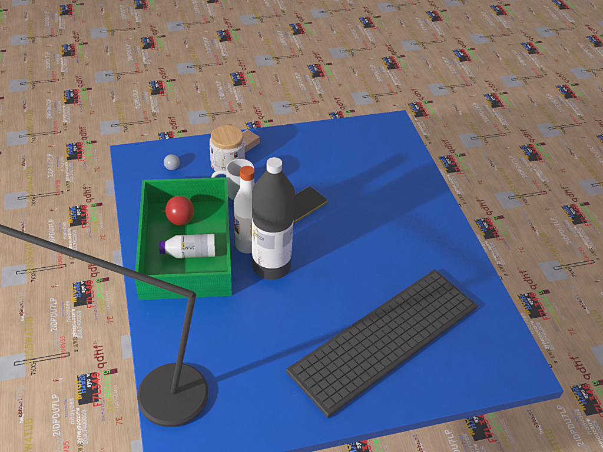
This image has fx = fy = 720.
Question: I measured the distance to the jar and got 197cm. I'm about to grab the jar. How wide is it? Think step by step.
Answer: Distance = 197.0 cm (as stated)
Endpoints: (210, 148), (244, 146)
Size in the image = √((244 - 210)² + (148 - 146)²) = 34 px
Physical size = distance · size in the image / focal length = 197.0 · 34 / 720 = 9.3 cm
